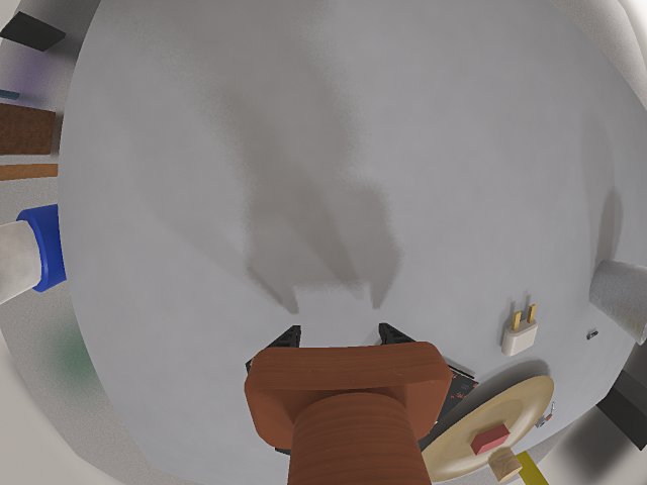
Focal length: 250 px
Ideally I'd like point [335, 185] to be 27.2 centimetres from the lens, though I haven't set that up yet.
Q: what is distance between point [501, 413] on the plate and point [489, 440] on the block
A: approximately 4 centimetres
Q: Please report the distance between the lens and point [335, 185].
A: approximately 15.2 centimetres
